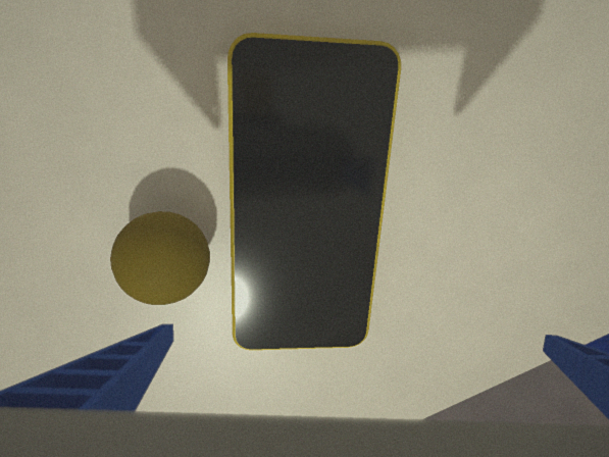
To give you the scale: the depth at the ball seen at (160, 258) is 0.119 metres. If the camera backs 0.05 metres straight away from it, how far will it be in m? That would be 0.169 metres.
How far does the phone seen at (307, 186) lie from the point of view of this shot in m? 0.144 metres from the camera.
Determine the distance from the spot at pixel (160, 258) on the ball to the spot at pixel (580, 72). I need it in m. It comes to 0.173 metres.
